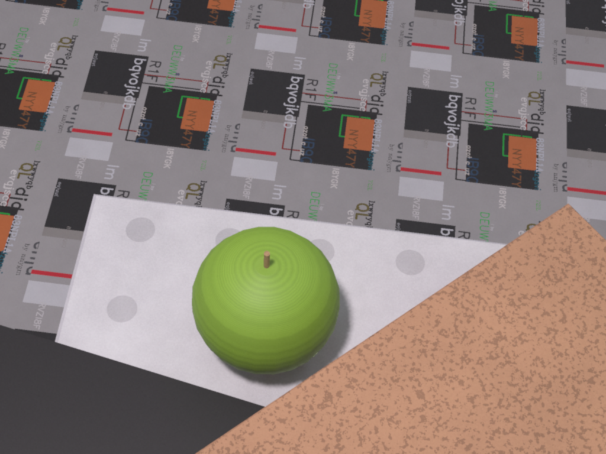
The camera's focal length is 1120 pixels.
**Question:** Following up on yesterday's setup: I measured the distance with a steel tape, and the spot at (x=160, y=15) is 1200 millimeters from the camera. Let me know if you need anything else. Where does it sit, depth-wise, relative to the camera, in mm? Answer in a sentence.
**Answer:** I'll go with the given 1200 millimeters.

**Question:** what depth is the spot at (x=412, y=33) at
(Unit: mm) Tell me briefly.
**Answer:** 1200 millimeters.

